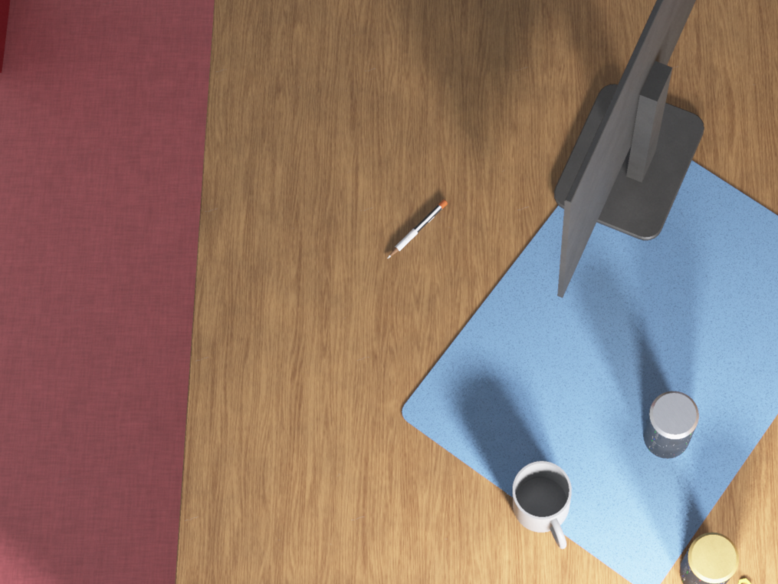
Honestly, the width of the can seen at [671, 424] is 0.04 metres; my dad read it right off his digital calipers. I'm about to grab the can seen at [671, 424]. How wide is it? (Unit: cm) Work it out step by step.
Physical size = 4.0 cm (from the question)
No estimate is needed, so the answer is 4.0 cm.
